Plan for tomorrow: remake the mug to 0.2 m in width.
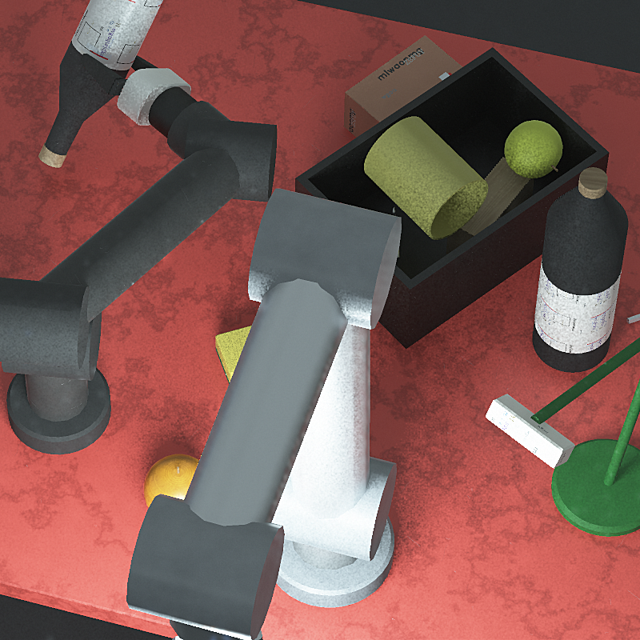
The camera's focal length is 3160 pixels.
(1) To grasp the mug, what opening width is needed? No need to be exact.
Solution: roughly 0.1 m
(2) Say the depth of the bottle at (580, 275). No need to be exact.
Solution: roughly 3.4 m
